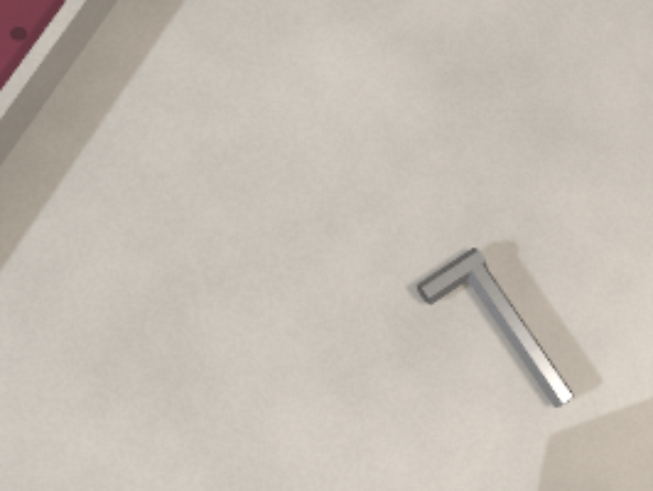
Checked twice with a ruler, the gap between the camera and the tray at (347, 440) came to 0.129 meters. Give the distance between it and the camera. 0.129 meters
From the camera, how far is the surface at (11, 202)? Around 0.139 meters
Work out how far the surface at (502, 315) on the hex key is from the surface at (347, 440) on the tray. Around 0.04 meters
